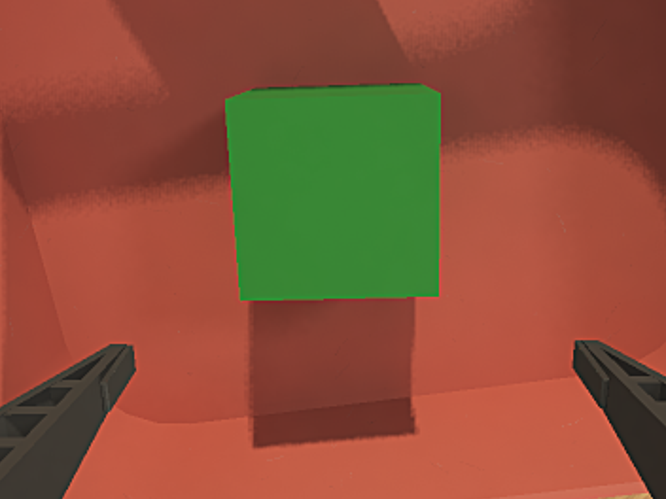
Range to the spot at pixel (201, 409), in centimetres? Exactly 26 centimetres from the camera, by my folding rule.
26 centimetres
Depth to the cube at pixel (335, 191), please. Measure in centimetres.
Roughly 17.4 centimetres
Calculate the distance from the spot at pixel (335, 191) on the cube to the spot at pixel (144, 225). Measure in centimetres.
Roughly 9.5 centimetres
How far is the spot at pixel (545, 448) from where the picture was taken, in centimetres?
Roughly 21.3 centimetres
